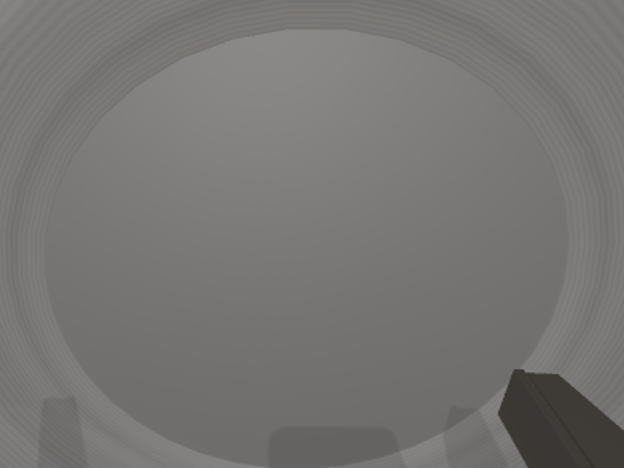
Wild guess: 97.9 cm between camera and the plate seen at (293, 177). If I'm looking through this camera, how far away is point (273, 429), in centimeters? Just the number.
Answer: 15.6
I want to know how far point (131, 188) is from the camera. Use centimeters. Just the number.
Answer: 11.4
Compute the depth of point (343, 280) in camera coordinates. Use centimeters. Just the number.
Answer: 13.3
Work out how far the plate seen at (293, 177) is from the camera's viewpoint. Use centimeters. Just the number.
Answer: 11.7
